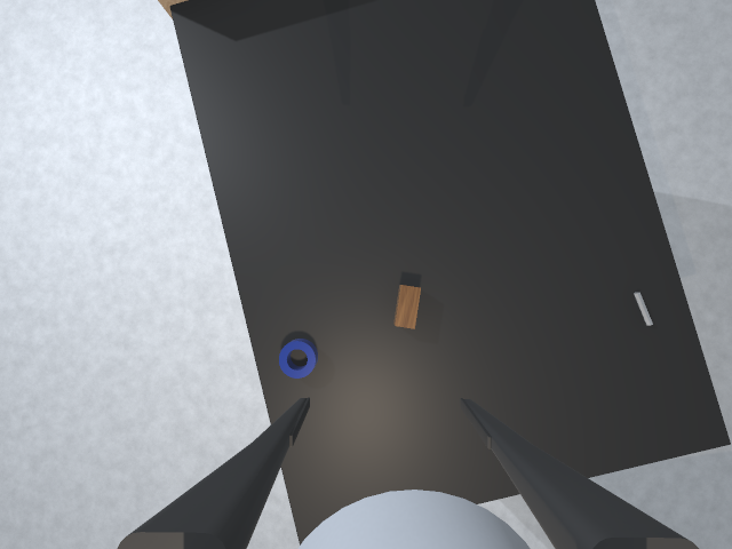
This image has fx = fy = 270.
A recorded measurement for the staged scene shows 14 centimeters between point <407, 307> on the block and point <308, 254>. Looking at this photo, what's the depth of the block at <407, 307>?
About 31.6 centimeters.
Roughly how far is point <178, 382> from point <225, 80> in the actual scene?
About 113.1 centimeters.
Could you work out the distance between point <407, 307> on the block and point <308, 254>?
14 centimeters.
